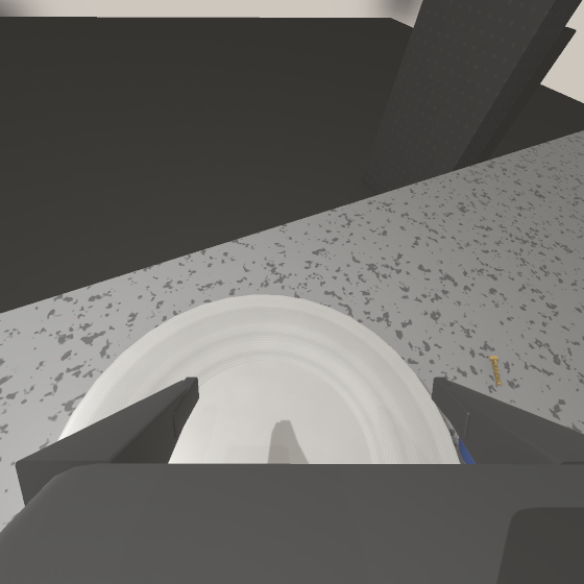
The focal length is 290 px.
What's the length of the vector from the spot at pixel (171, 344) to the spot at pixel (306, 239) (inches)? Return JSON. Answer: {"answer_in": 7.1}
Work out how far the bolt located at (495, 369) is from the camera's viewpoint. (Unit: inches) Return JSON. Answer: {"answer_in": 9.9}
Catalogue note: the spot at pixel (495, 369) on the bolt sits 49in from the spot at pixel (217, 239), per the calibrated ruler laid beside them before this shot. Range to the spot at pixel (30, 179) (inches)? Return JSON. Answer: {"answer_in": 56.3}
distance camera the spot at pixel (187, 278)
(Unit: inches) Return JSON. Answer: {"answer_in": 10.9}
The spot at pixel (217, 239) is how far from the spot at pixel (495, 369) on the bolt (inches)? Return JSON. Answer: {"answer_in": 49}
